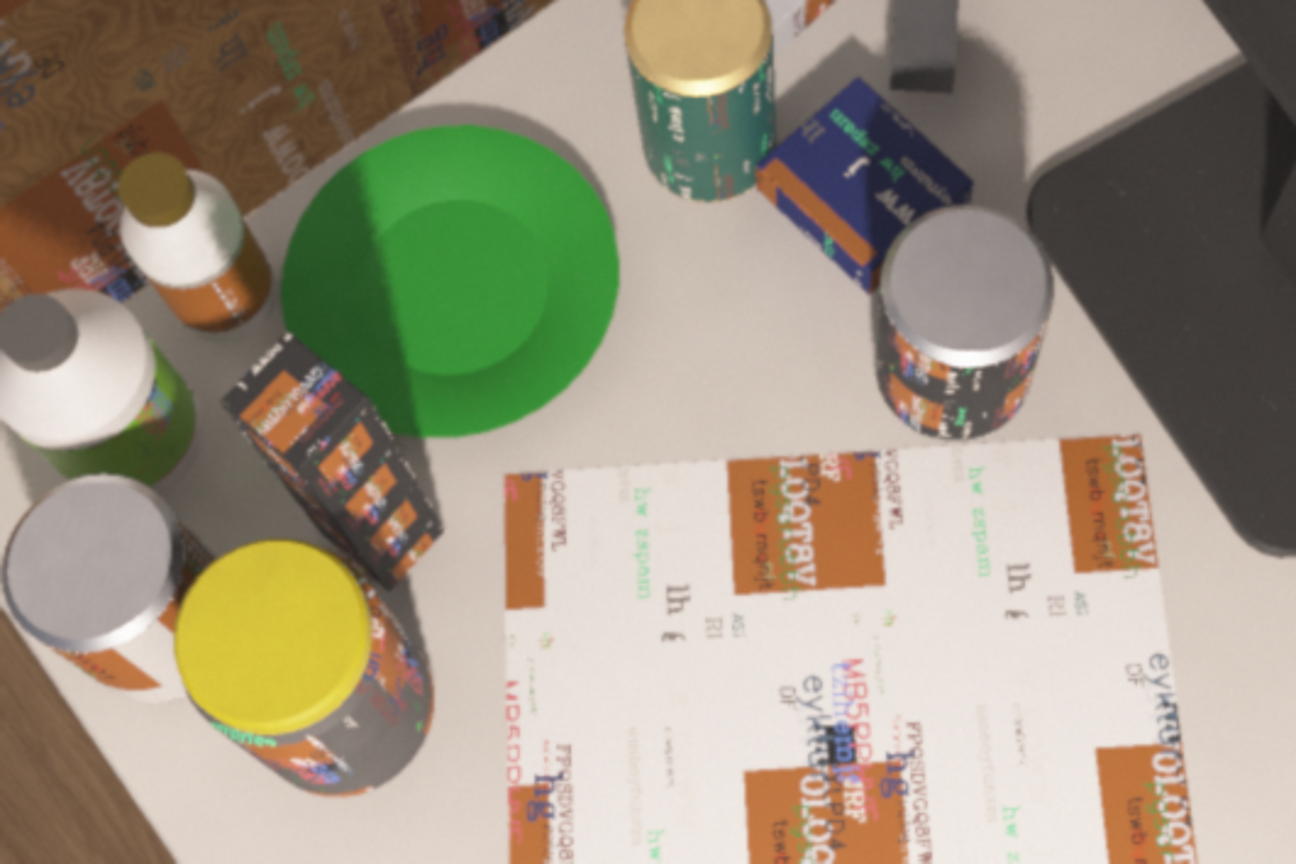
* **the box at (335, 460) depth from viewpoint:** 32.7 inches
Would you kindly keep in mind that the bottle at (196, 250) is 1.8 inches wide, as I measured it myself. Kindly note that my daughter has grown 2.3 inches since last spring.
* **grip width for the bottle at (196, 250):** 1.8 inches
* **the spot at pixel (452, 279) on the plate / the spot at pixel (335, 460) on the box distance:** 8.2 inches
